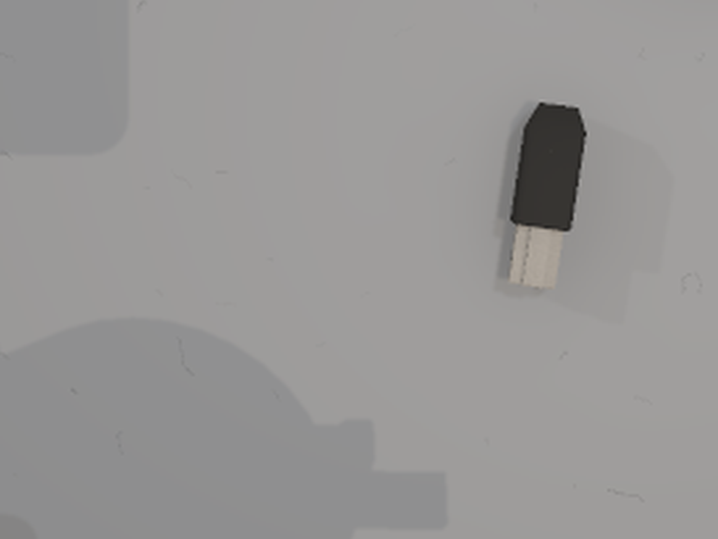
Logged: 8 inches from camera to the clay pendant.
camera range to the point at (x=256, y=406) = 12 inches
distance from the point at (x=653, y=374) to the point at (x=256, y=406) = 4 inches
